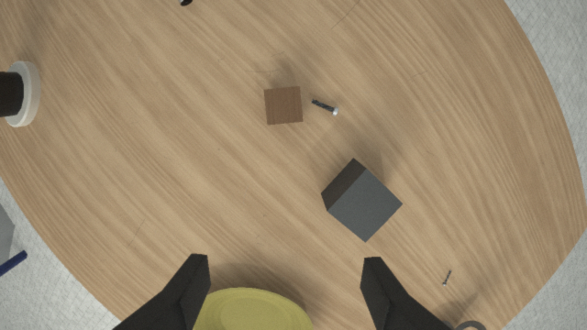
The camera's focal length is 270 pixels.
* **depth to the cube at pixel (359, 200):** 8 inches.
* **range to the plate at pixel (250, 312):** 11 inches.
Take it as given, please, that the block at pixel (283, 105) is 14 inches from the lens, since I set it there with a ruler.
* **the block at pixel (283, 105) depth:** 14 inches.
